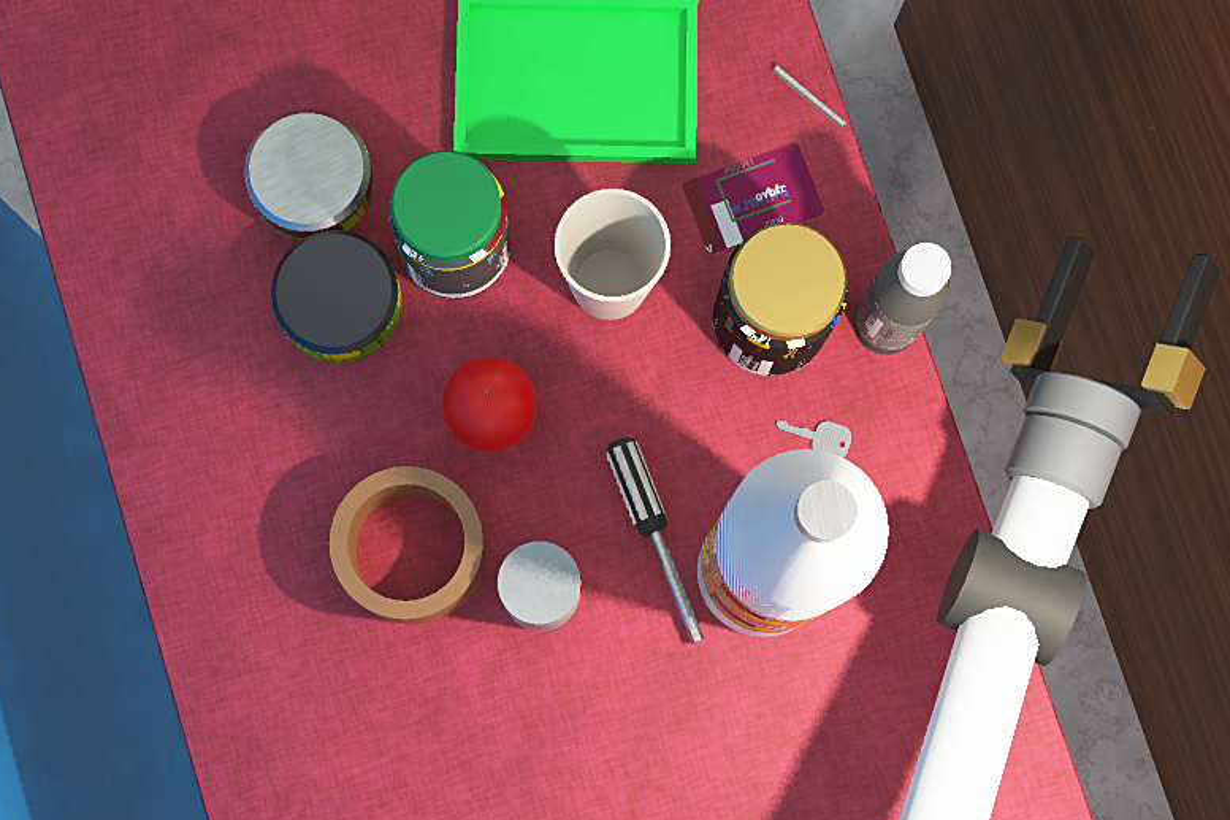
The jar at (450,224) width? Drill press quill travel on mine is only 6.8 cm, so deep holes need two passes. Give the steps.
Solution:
Depth ≈ 113.6 cm
Endpoints: (396, 242), (504, 206)
Size in the image = √((504 - 396)² + (242 - 206)²) = 114 px
Focal length ≈ 1800 px
Physical size = depth · size in the image / focal length = 113.6 · 114 / 1800 = 7.2 cm
